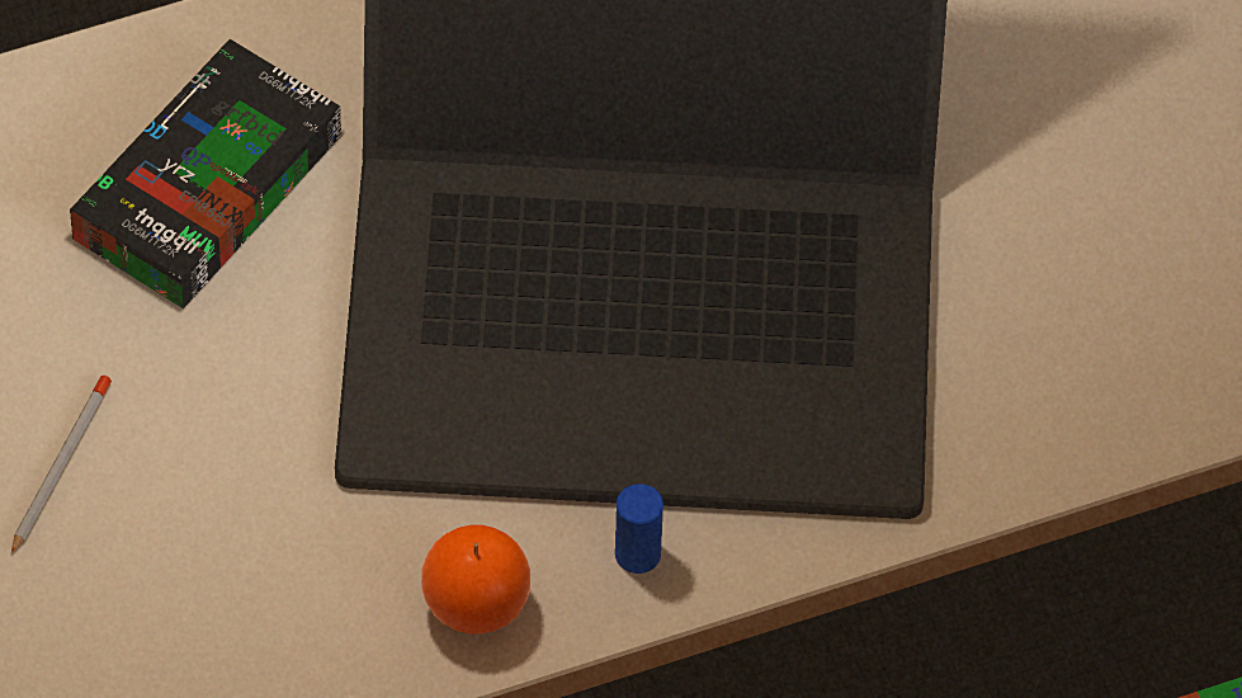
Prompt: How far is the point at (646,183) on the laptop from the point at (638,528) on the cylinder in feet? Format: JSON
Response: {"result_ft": 0.9}

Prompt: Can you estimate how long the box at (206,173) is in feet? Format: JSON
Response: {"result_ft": 0.5}

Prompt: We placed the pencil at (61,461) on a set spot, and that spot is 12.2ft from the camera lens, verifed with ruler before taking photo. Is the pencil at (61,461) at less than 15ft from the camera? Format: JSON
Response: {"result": true}

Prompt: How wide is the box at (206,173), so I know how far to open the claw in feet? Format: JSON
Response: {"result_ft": 0.3}

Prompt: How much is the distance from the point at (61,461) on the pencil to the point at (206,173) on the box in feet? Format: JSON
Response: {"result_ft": 0.7}

